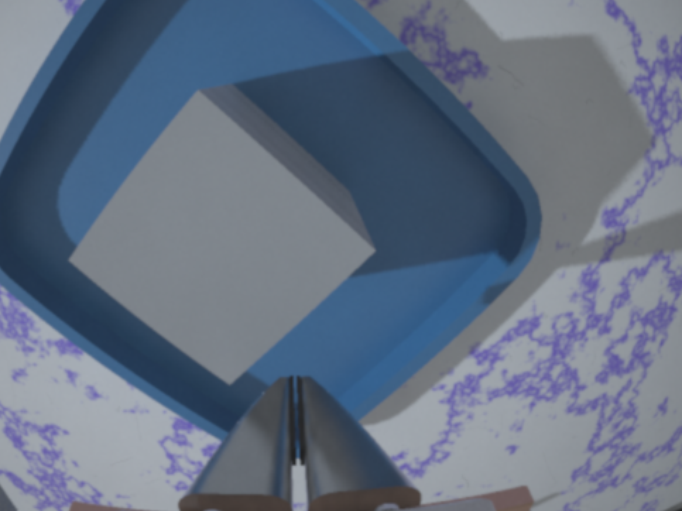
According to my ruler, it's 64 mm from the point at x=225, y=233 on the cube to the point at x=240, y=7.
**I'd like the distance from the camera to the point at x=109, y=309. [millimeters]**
133 mm.

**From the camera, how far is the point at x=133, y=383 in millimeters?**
132 mm.

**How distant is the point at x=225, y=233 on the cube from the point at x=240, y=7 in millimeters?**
64 mm.

